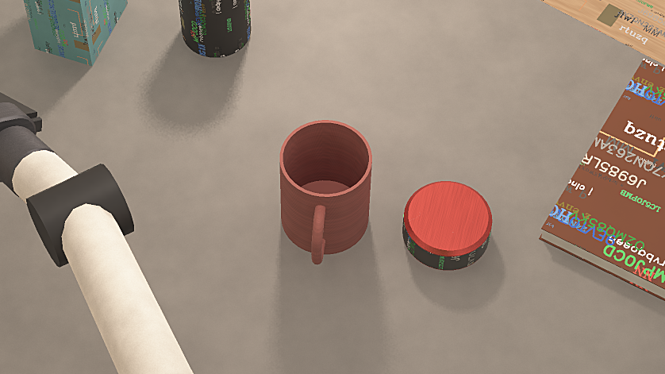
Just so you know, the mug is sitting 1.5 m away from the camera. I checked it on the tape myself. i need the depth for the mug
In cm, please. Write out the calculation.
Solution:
Depth ≈ 150.0 cm (your figure)
Answer: 150.0 cm
